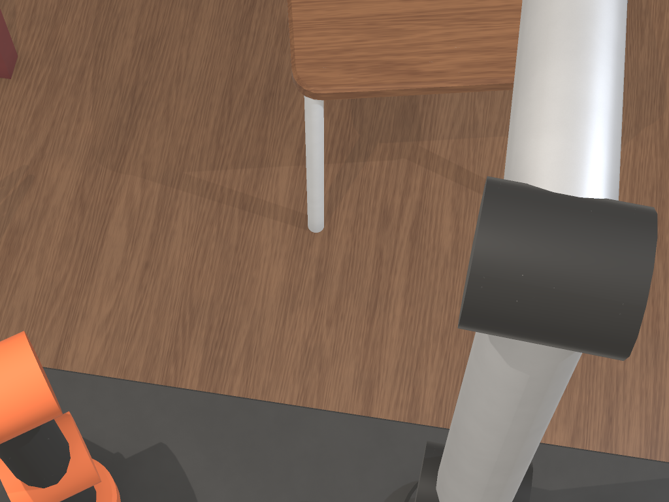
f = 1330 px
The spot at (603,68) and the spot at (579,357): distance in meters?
0.185 m

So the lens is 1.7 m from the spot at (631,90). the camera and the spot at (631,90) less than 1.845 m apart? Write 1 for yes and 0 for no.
1

